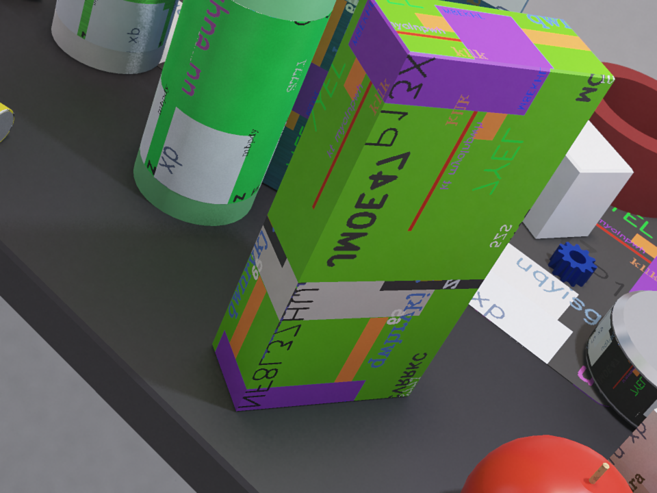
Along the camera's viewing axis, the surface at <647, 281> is 0.598 m out.
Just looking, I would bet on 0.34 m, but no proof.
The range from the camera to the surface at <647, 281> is 0.598 m.
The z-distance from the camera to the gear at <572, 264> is 0.559 m.
